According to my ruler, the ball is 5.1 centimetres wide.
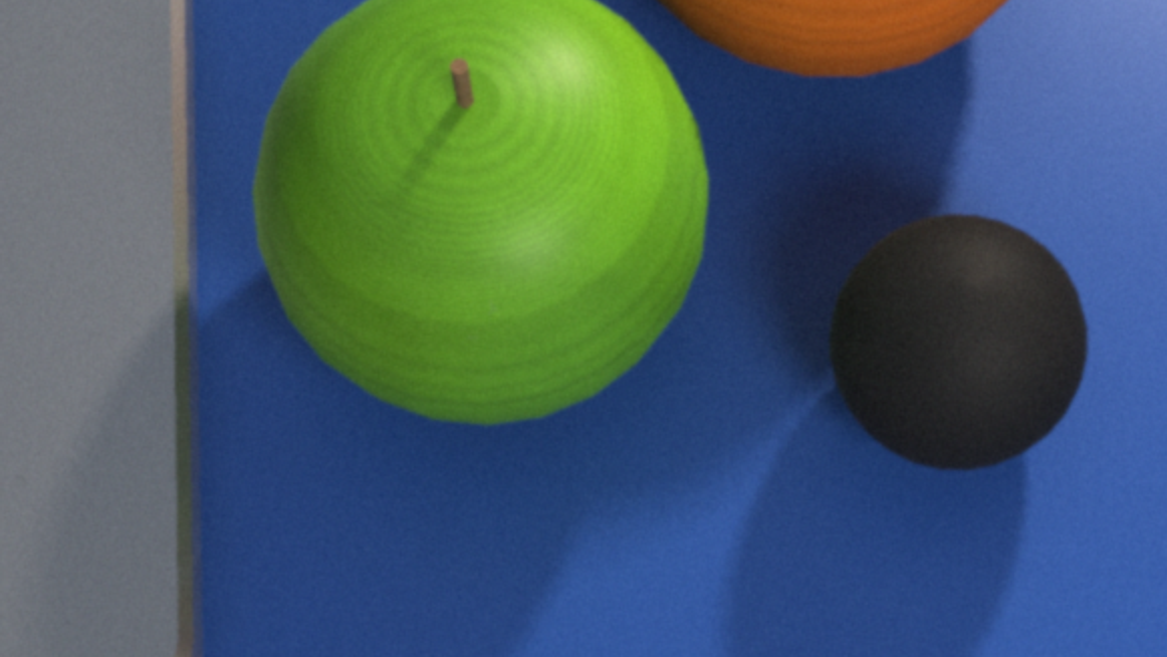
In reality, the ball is 5.1 centimetres wide.
